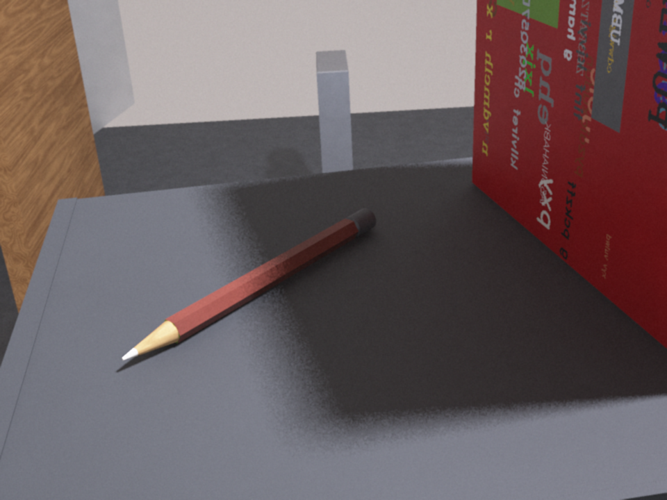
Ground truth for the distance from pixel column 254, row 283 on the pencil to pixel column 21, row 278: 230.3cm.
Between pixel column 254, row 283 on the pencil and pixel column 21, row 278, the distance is 230.3cm.
